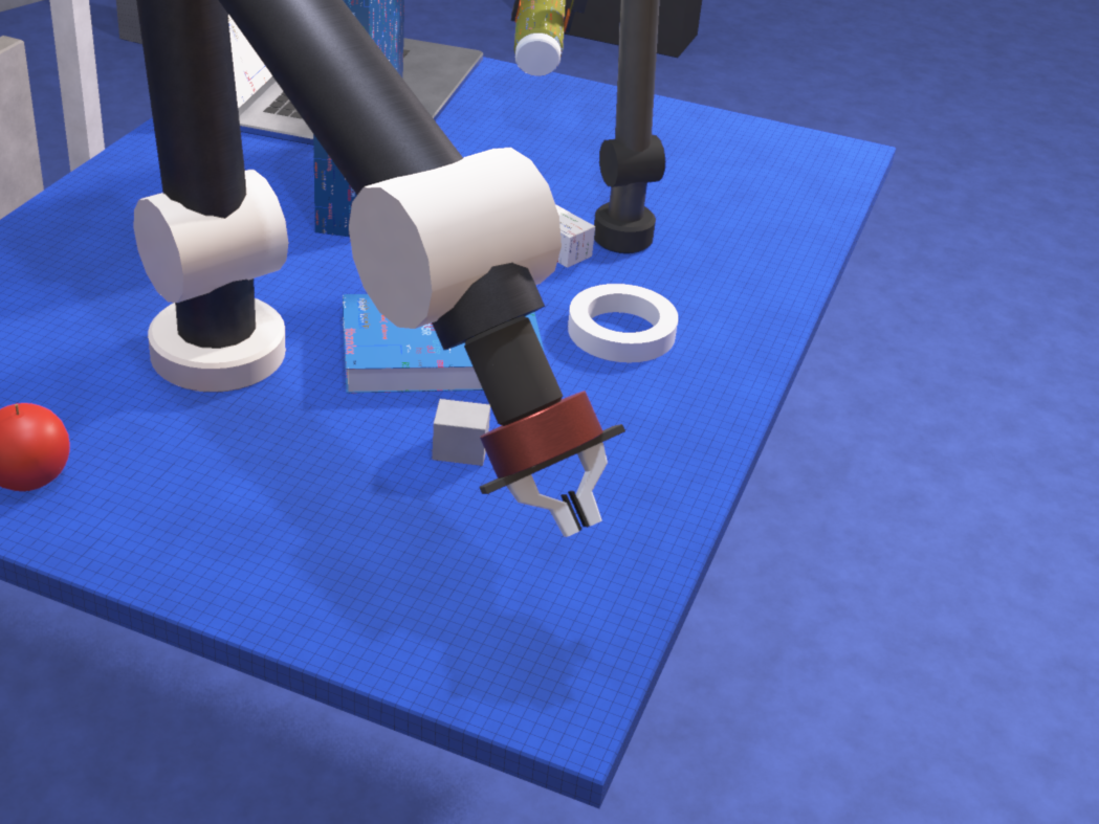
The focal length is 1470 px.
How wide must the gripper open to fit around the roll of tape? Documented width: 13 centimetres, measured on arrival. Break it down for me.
True size: about 13.0 cm, as given
So the width is 13.0 cm.
